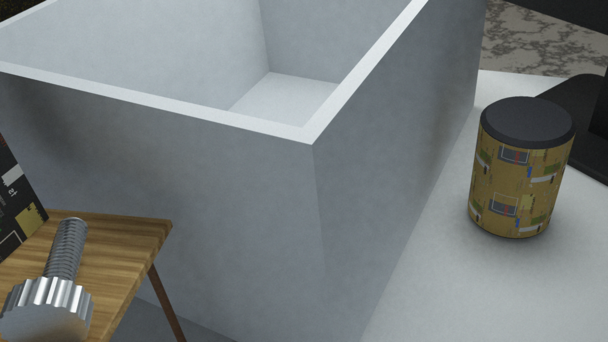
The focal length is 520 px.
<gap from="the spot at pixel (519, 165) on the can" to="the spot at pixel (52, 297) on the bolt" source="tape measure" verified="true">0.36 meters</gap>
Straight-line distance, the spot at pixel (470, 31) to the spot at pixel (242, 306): 0.361 meters.
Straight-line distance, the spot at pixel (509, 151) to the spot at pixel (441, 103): 0.089 meters.
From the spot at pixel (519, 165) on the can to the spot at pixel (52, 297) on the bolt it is 0.36 meters.
